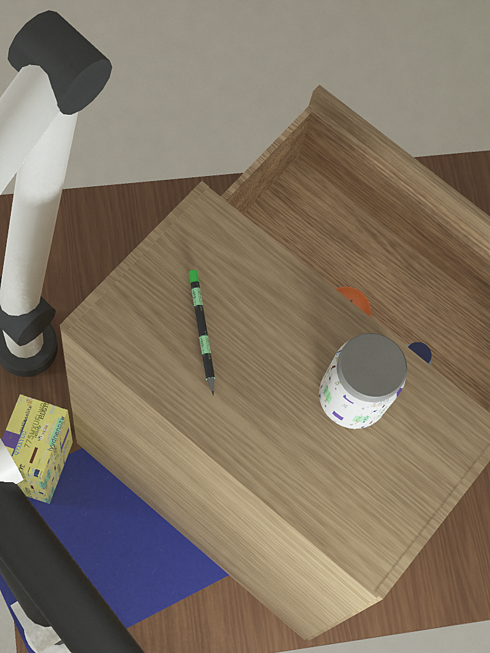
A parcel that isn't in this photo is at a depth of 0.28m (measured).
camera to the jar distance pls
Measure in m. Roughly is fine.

1.13m

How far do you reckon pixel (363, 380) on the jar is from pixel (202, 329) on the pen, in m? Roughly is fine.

0.2m

